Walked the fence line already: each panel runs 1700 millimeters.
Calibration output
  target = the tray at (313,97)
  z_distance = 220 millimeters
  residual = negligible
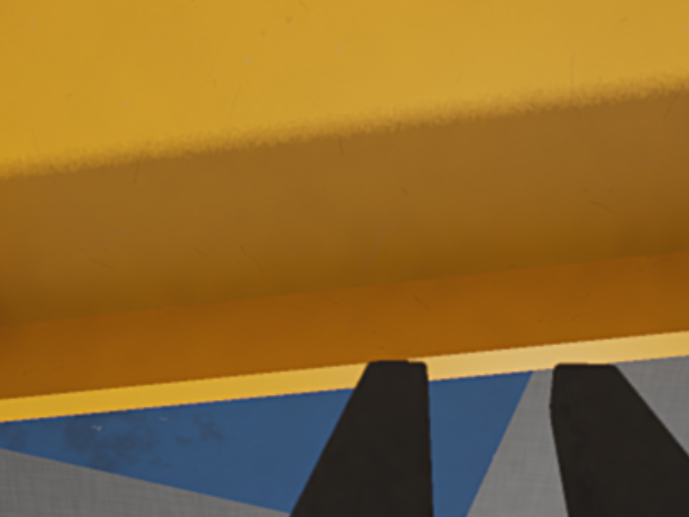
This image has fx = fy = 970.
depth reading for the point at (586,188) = 227 millimeters
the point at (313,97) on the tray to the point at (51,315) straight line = 95 millimeters
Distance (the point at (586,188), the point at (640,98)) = 25 millimeters
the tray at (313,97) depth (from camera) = 220 millimeters
